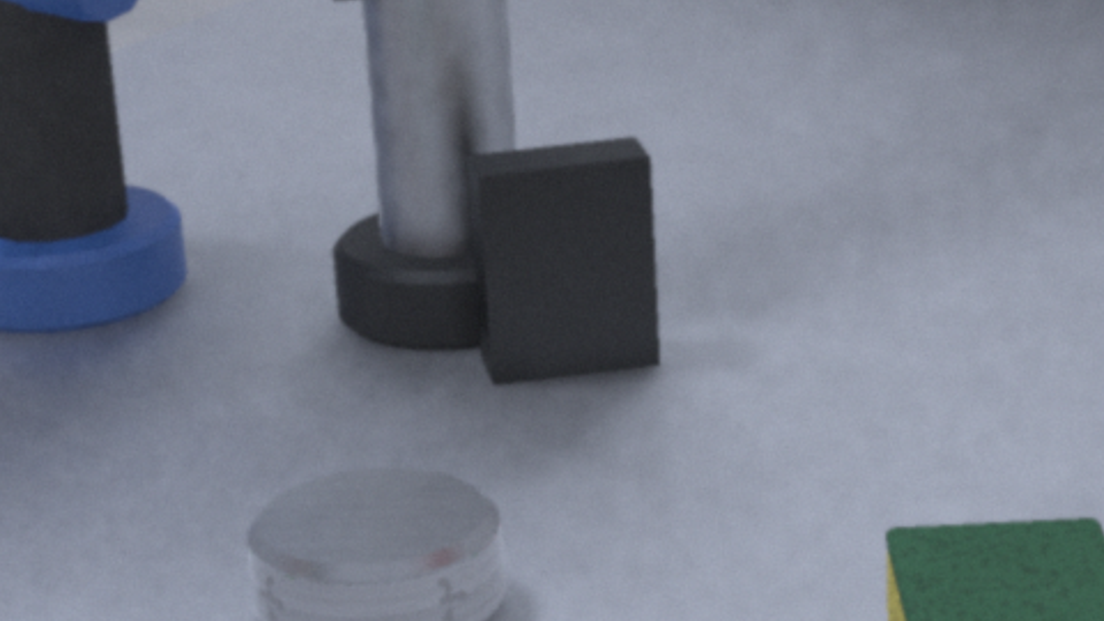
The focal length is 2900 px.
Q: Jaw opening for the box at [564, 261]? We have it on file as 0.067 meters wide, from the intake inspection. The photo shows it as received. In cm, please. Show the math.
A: Real size = 6.7 cm (from the question)
So the width is 6.7 cm.
